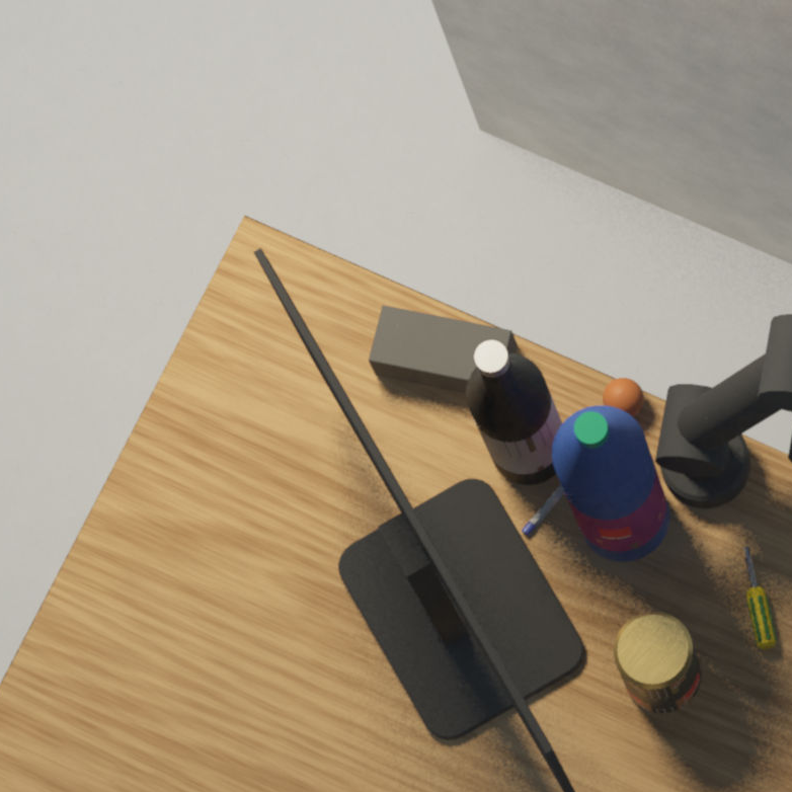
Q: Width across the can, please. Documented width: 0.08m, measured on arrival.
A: 0.08m wide.
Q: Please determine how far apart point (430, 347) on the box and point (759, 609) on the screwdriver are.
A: Straight line: 0.44m.
